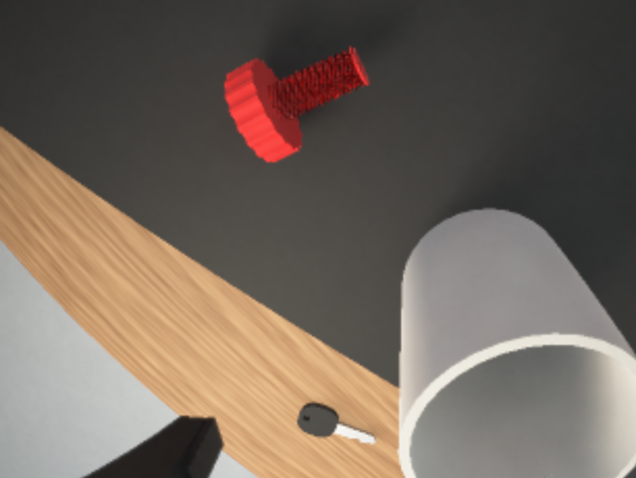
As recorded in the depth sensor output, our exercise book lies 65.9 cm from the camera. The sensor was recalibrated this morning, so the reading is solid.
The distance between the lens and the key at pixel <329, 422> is 24.1 cm.
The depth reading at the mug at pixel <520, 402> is 17.2 cm.
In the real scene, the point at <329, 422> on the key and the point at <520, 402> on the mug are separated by 10.9 cm, point to point.
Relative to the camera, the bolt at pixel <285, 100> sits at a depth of 16.3 cm.
